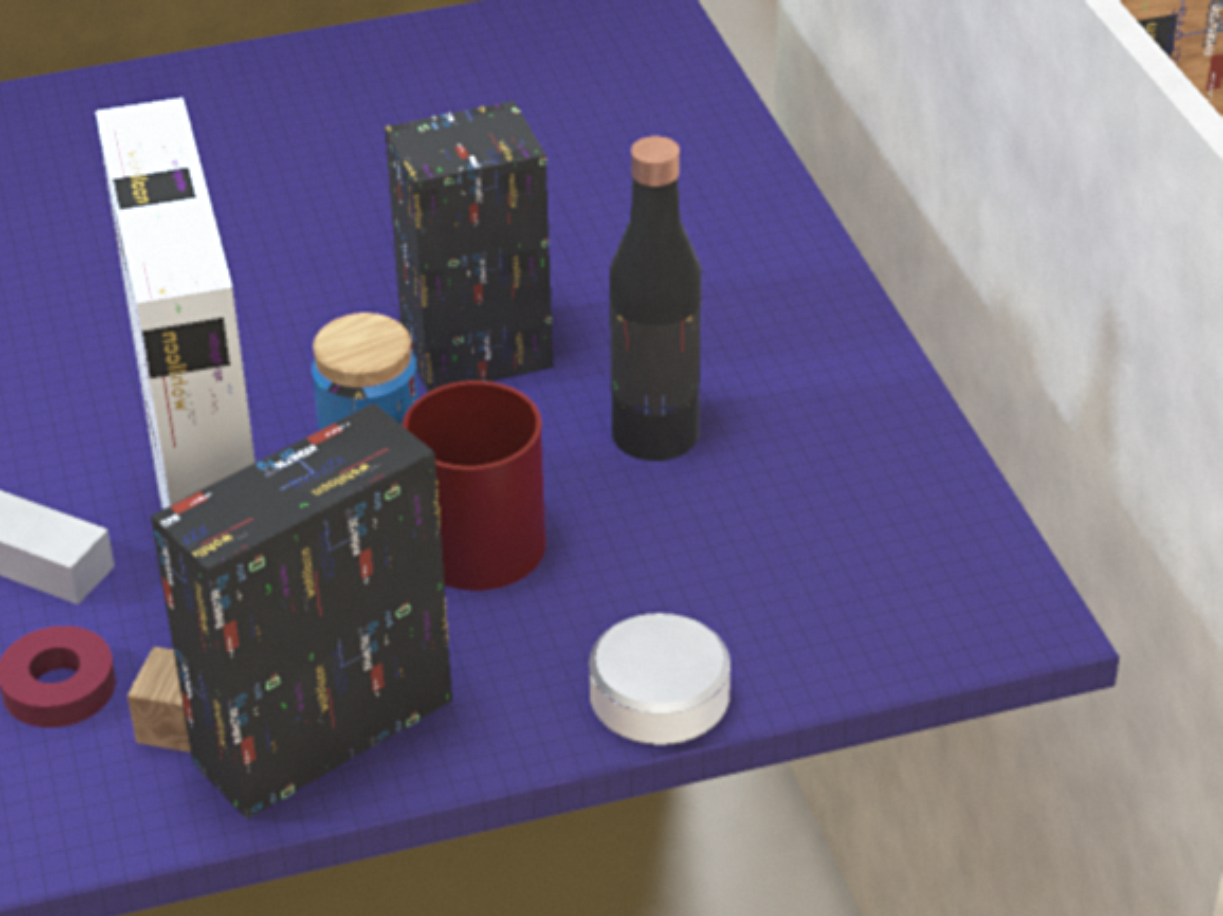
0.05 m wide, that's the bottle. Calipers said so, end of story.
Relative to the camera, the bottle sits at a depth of 1.47 m.
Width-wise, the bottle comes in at 0.05 m.
